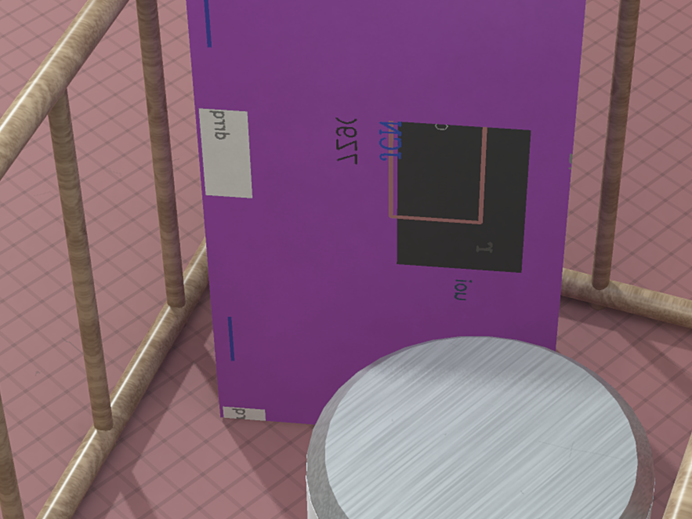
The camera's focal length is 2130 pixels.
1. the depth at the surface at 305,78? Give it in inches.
Approx. 20 inches
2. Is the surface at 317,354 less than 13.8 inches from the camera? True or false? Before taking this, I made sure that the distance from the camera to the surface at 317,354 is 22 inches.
False
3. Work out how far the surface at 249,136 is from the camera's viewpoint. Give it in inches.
Approx. 19.9 inches
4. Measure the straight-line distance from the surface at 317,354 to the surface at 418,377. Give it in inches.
Approx. 4.4 inches
